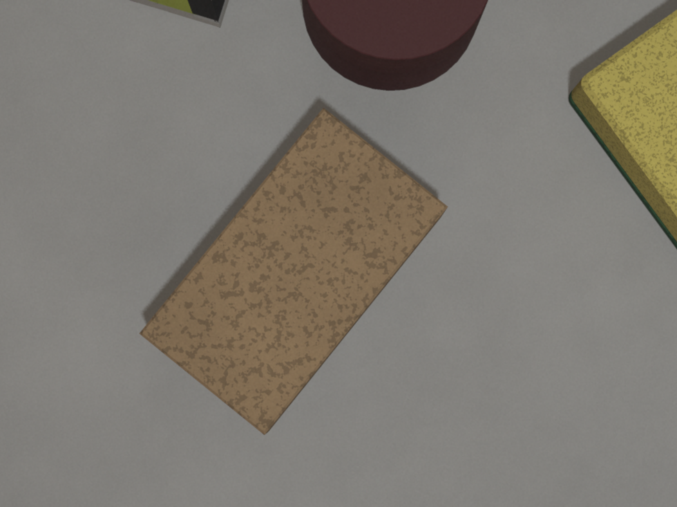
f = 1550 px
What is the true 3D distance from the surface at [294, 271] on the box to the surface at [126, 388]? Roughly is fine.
8 cm

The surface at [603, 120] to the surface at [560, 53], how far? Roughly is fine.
4 cm

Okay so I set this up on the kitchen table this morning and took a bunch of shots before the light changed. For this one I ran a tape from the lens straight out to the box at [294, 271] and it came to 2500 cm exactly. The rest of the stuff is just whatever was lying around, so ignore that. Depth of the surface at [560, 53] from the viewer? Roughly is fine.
54 cm

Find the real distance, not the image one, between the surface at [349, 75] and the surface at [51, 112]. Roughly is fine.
10 cm

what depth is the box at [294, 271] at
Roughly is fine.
I think there's been a mix-up: it looks like 49 cm, not 2500 cm.

